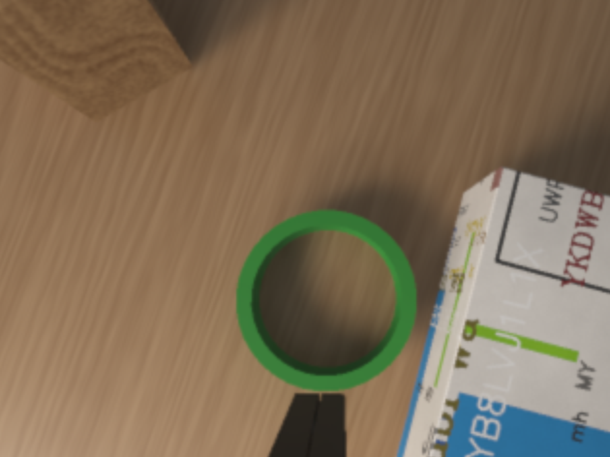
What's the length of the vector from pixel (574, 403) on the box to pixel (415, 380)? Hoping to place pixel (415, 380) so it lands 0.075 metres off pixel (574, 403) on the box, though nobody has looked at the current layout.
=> Around 0.085 metres.
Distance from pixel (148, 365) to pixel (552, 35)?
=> Around 0.296 metres.
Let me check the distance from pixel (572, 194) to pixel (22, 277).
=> Around 0.284 metres.
